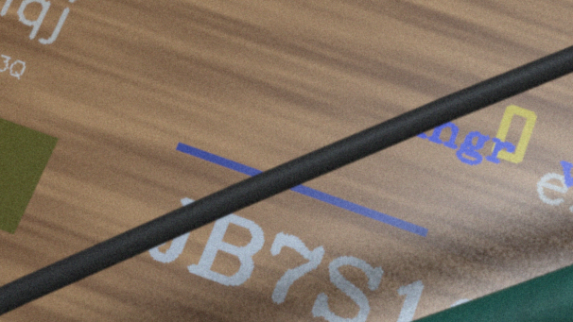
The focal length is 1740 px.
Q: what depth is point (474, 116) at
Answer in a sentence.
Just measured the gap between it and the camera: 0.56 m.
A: The depth is 0.56 m.
